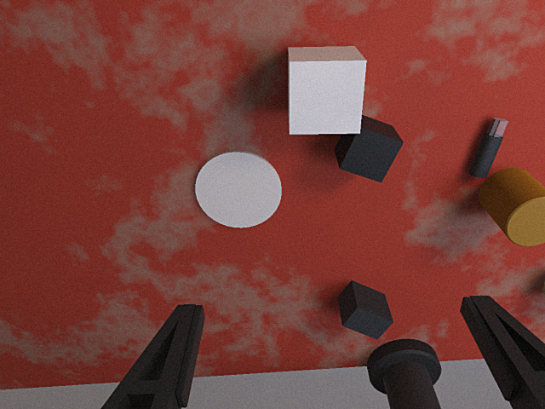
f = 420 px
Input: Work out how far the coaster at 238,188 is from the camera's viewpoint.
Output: That's 16.3 inches.
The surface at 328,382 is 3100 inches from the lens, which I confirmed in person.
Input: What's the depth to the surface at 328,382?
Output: About 74 inches, going by the photo. Is 3100 inches a typo?
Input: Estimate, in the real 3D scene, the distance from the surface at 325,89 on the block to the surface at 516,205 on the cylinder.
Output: They're about 7.7 inches apart.
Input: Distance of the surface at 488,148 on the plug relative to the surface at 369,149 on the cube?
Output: About 4.6 inches, straight-line.
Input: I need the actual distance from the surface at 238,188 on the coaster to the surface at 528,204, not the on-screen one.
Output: They're about 10.1 inches apart.
